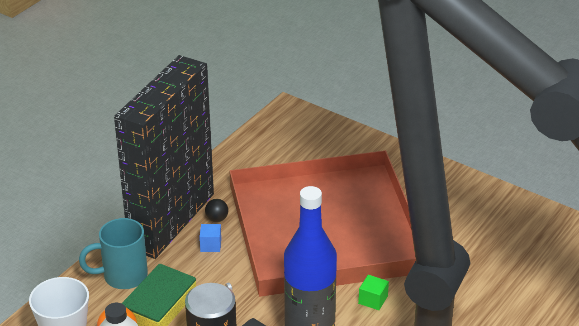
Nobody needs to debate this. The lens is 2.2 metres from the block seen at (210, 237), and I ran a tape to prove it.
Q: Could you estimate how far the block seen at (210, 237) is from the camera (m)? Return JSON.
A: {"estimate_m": 2.2}
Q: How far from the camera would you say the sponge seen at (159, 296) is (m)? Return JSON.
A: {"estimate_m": 2.09}
